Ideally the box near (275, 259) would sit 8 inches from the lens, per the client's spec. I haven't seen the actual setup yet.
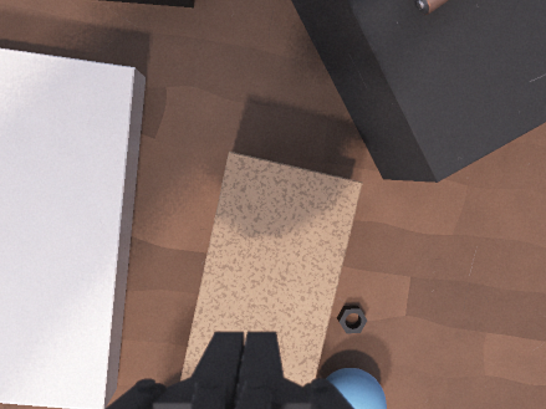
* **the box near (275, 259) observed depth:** 10 inches
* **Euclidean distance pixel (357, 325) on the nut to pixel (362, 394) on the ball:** 2 inches
